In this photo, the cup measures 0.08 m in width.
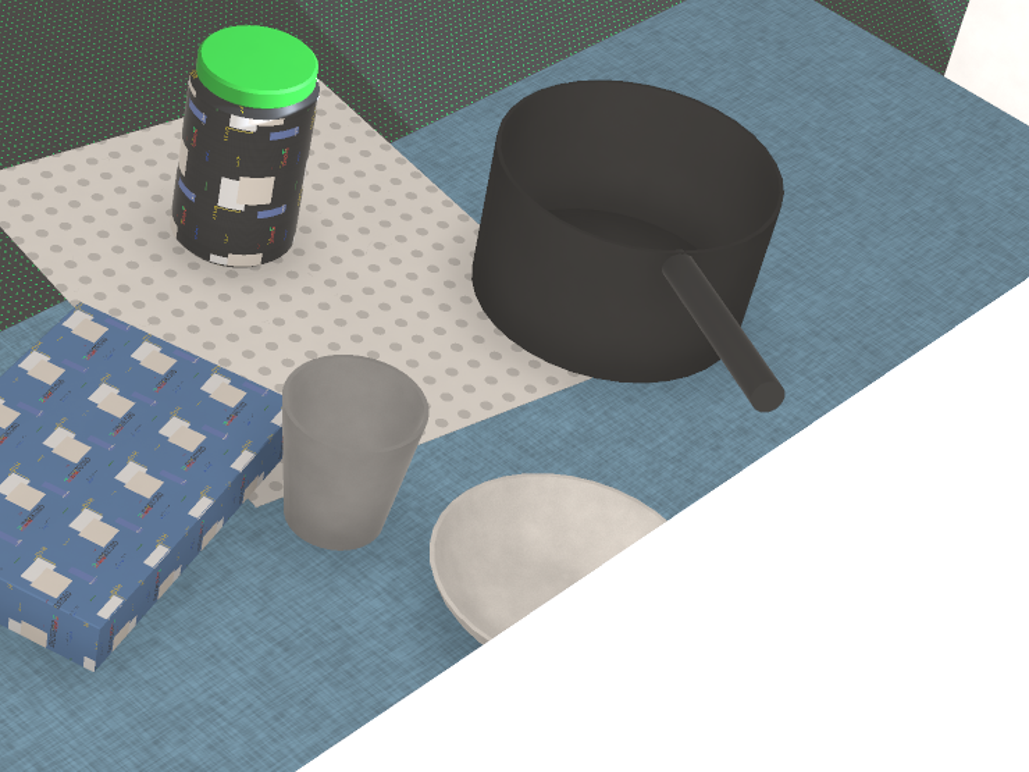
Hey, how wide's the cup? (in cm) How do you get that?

True size: about 8.0 cm (as stated)
There's nothing to calculate: the width is 8.0 cm.
